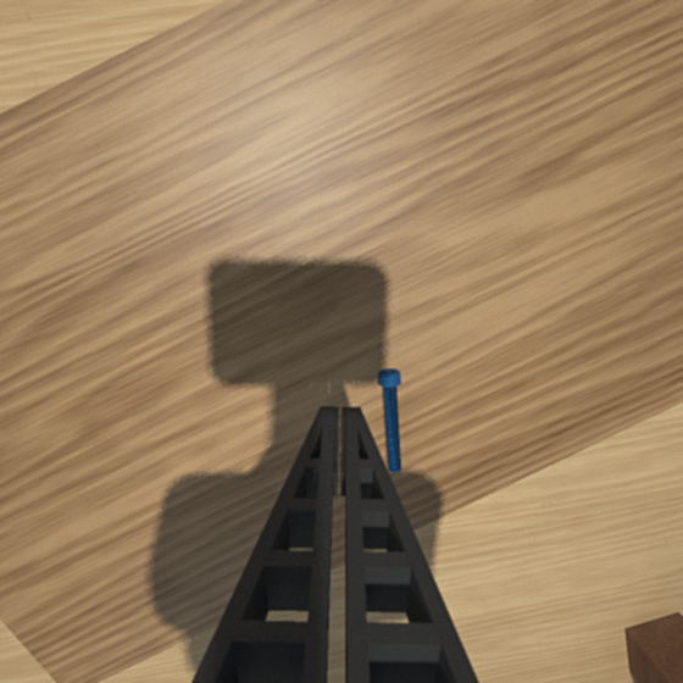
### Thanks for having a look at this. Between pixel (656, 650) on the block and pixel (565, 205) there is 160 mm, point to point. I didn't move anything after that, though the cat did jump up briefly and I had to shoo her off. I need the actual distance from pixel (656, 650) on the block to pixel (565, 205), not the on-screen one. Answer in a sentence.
I get 160 mm.

